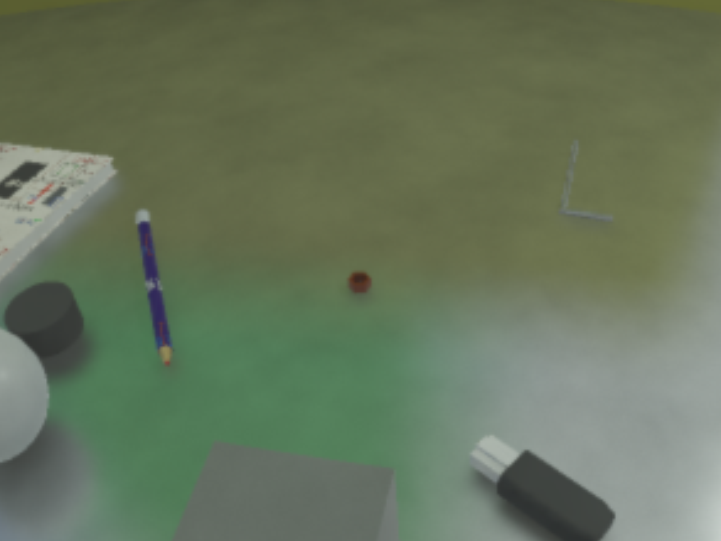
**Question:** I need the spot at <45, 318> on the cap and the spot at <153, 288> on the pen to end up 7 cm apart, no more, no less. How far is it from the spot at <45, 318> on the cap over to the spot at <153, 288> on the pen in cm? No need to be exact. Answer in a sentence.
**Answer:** I'd say 5 cm.

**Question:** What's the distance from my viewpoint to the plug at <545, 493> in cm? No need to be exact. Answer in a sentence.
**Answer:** It's roughly 23 cm from the lens.

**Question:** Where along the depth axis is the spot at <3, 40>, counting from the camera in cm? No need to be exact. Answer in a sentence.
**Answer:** The depth is 71 cm.

